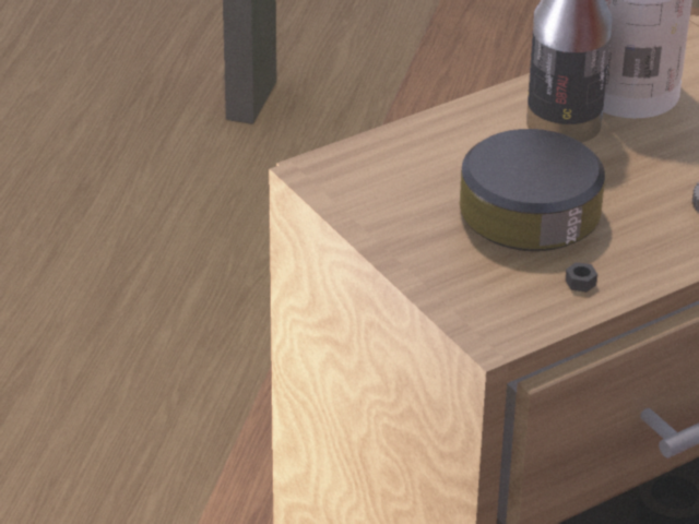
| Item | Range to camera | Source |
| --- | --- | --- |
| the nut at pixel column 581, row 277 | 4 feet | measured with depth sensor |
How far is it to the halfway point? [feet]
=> 2 feet
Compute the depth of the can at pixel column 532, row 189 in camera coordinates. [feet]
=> roughly 4.1 feet
